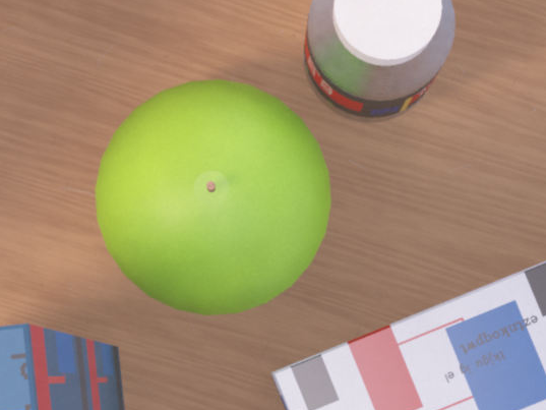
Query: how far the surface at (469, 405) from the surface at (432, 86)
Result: ~10.8cm.
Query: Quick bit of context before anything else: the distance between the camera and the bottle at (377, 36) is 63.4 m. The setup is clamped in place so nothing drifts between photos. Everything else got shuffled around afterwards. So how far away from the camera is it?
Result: About 63.4cm, going by the photo. Is 63.4 m a typo?
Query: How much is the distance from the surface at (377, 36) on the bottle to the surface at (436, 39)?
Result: ~2.6cm.
